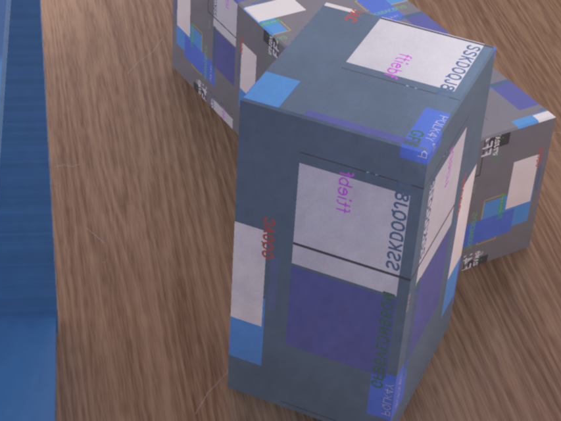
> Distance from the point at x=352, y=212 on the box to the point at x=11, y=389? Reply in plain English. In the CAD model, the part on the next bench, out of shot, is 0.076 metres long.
The direct distance between the point at x=352, y=212 on the box and the point at x=11, y=389 works out to 0.148 metres.
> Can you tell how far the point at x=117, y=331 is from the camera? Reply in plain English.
The z-distance from the camera to the point at x=117, y=331 is 0.558 metres.
